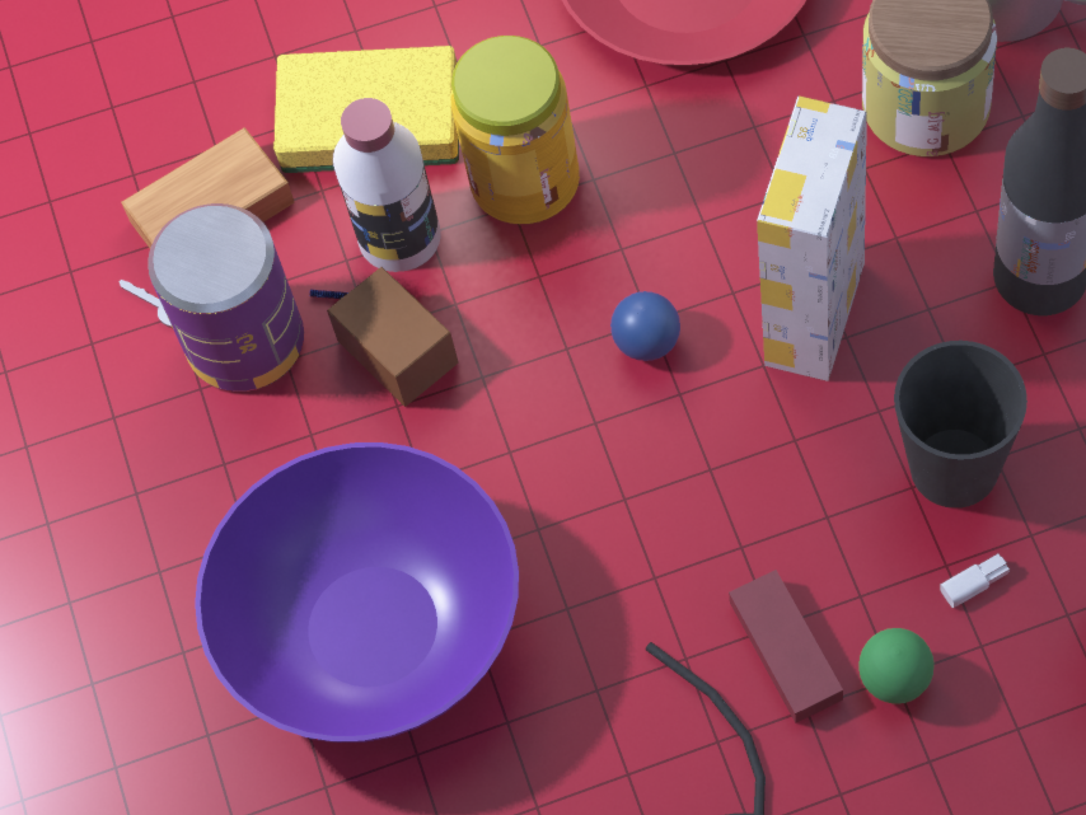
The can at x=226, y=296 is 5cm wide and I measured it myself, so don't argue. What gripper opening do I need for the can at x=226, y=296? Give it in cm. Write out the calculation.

Real span = 5.0 cm (your figure)
So the width is 5.0 cm.
